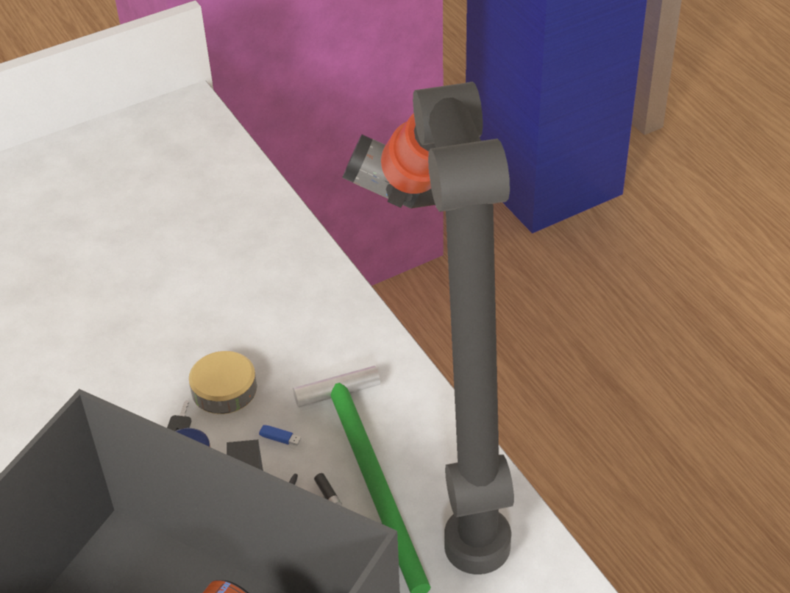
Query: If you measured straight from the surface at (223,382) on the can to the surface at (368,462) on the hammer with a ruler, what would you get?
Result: Looks like 0.7 ft.
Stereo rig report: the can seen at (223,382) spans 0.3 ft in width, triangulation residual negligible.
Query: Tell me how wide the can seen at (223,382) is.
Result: The answer is 0.3 ft.
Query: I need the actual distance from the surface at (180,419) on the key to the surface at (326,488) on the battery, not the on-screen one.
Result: It comes to 0.8 ft.
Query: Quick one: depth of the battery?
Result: The camera is 6 ft from the battery.
